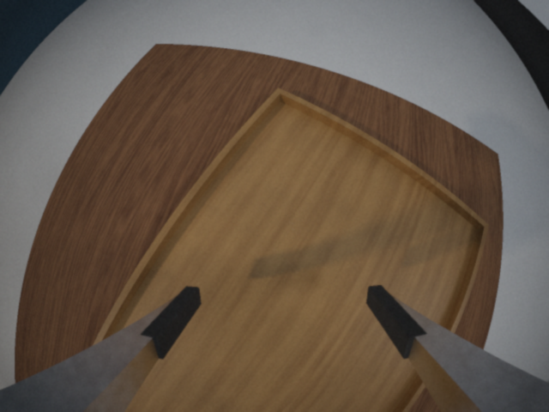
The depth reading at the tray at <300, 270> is 13 centimeters.
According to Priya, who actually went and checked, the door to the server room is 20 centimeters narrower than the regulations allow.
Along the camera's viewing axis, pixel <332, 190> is 14 centimeters out.
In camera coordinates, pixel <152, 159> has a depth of 15 centimeters.
